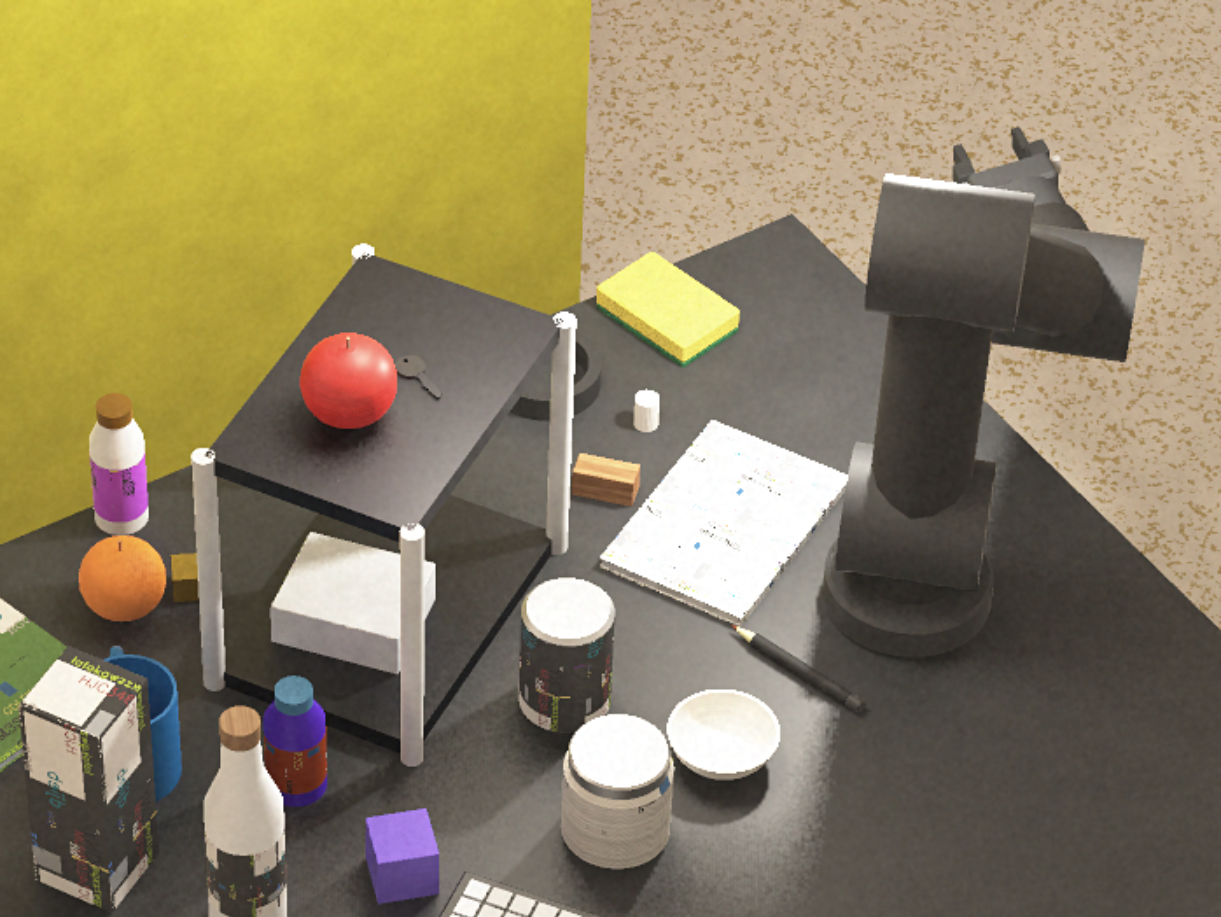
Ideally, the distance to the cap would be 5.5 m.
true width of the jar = 0.08 m.
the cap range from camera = 3.58 m.
